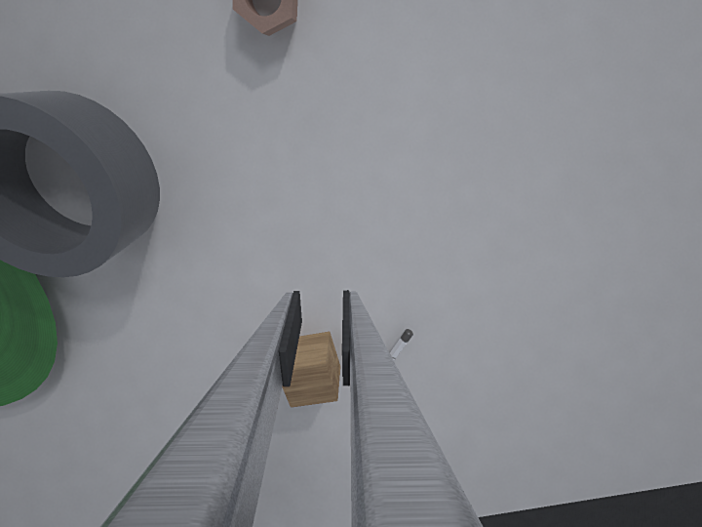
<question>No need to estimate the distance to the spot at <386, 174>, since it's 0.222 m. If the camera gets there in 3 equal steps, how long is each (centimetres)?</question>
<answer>That would be 7.4 centimeters.</answer>
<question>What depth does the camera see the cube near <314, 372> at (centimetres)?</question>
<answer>The camera is 24.9 centimeters from the cube near <314, 372>.</answer>
